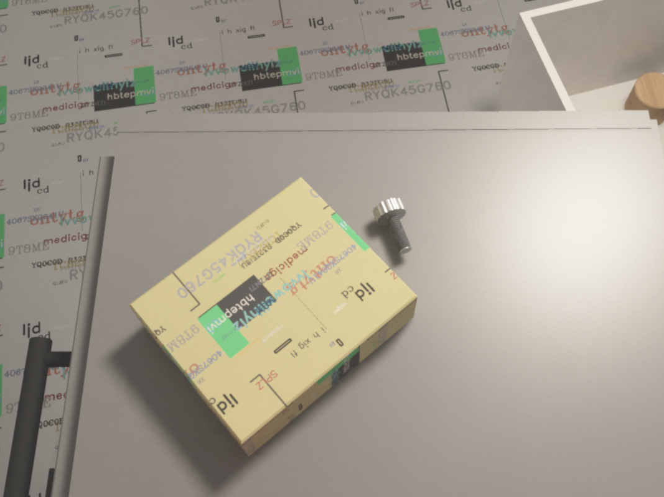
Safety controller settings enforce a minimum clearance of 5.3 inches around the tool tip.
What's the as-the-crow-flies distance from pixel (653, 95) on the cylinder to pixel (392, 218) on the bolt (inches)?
26.2
